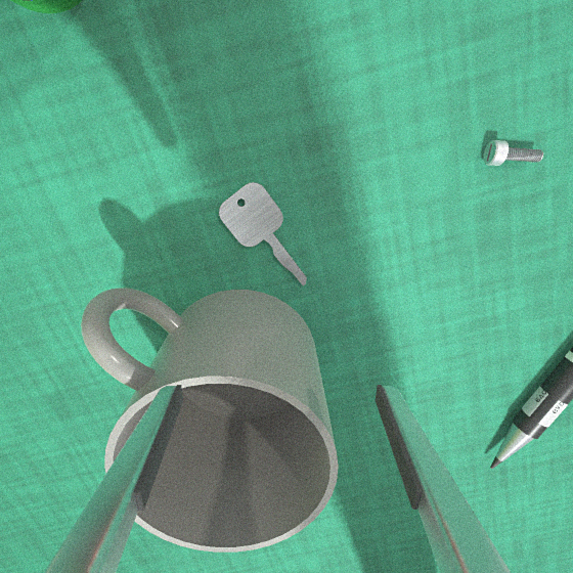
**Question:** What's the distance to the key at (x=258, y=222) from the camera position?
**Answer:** Approx. 18.7 centimetres

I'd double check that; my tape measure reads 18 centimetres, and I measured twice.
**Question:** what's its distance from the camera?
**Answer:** 18 centimetres

